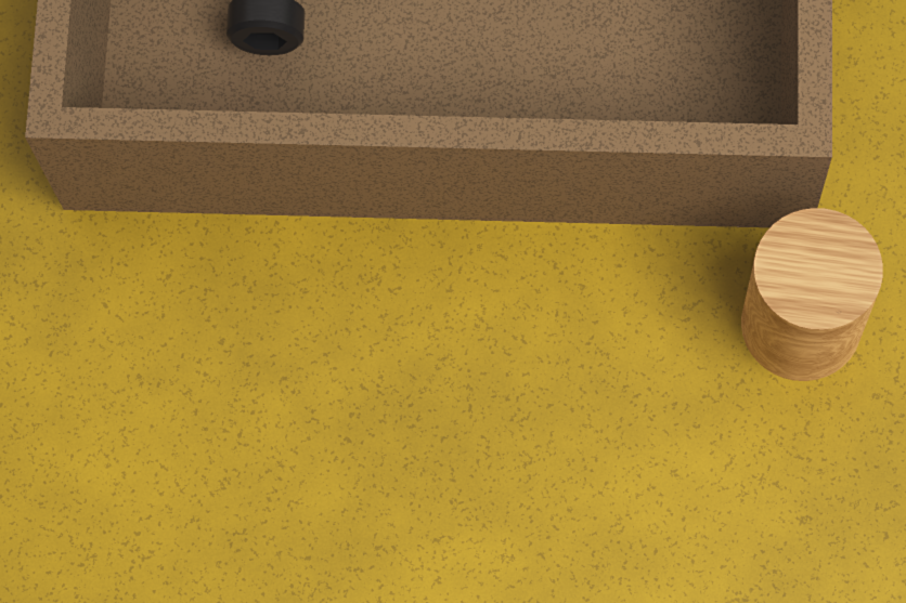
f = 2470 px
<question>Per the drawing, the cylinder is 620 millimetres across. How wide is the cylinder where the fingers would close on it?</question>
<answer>About 45 millimetres, going by the photo. Is 620 millimetres a typo?</answer>
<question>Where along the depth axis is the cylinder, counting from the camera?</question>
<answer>908 millimetres.</answer>
